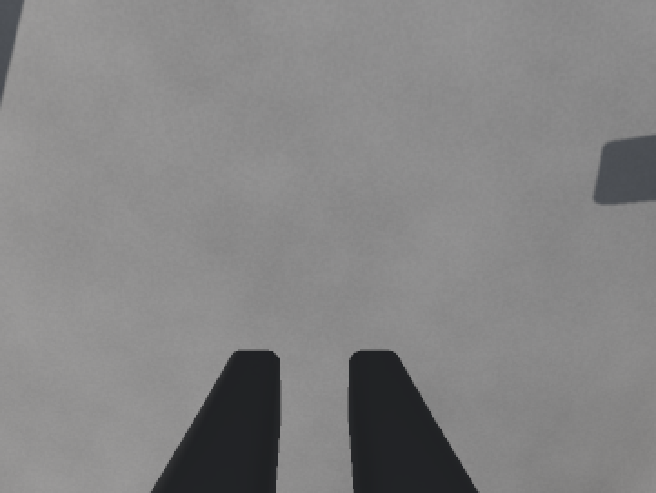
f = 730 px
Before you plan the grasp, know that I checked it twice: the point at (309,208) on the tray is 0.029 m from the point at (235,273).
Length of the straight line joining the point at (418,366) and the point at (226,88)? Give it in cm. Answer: 10 cm
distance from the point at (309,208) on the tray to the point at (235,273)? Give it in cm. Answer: 2.9 cm
